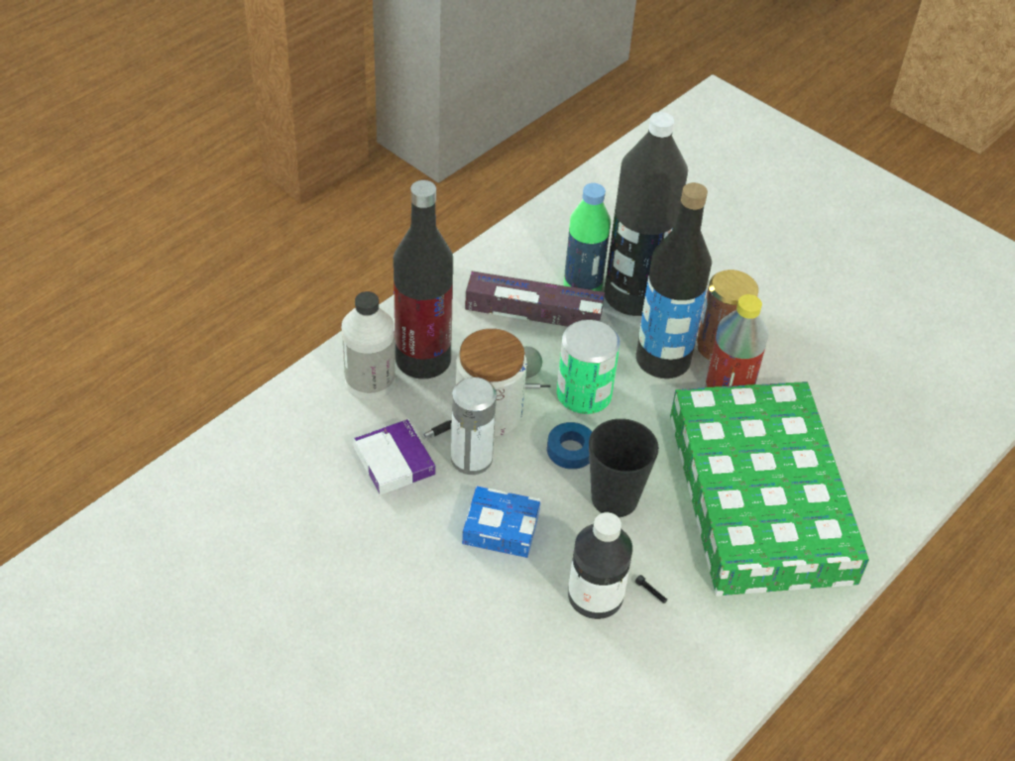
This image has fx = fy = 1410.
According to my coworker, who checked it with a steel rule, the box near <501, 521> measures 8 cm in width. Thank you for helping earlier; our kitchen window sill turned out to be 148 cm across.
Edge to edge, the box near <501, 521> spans 8 cm.
